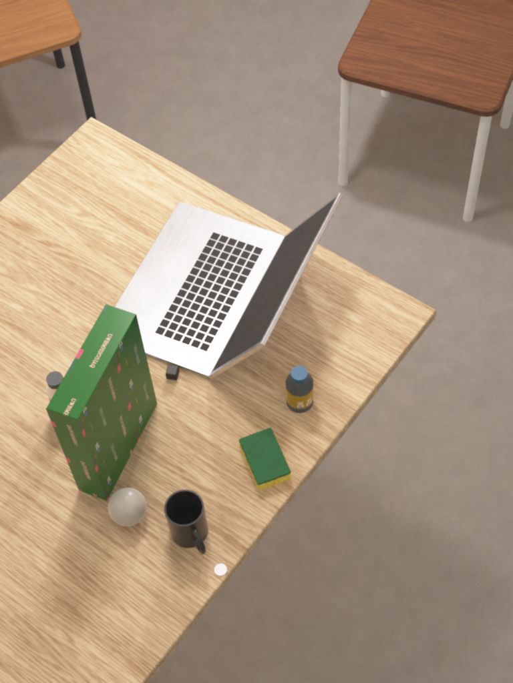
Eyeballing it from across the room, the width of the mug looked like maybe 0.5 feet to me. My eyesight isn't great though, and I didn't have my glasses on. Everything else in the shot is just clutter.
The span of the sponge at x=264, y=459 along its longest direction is 0.3 feet.
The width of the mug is 0.2 feet.
